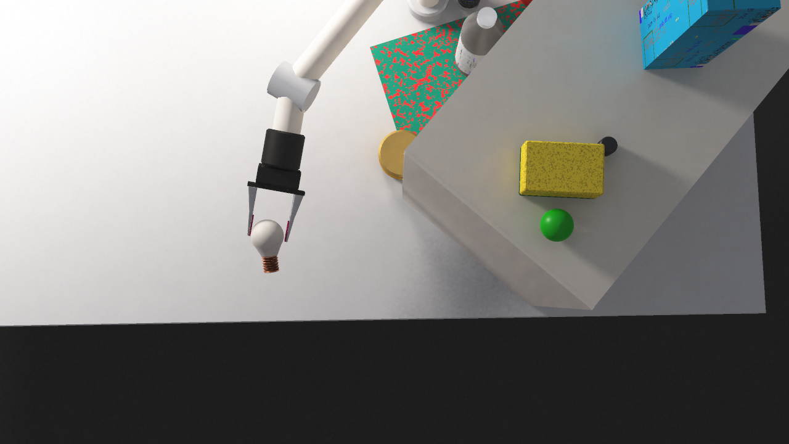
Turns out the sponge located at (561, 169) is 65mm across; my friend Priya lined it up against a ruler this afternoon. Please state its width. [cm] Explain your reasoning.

True span ≈ 6.5 cm (as stated)
Answer: 6.5 cm
